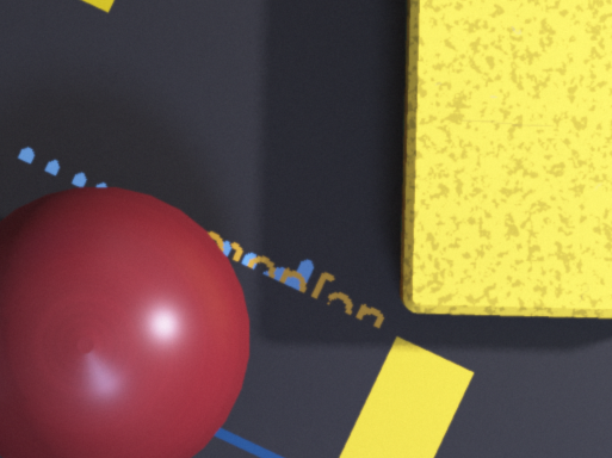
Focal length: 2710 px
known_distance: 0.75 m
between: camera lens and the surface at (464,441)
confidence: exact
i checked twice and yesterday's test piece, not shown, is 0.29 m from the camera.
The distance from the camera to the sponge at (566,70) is 0.71 m.
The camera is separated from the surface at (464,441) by 0.75 m.
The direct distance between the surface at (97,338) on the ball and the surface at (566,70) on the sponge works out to 0.14 m.
